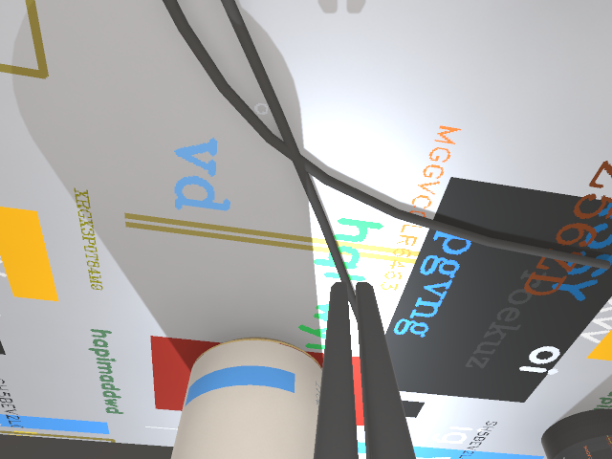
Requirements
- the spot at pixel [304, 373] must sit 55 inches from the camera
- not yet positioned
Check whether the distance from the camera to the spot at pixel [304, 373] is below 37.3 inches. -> yep
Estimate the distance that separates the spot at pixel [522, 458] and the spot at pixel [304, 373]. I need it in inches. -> 7.1 inches
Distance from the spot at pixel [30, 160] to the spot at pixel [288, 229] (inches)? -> 3.6 inches
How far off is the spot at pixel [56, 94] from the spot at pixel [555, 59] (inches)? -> 6 inches
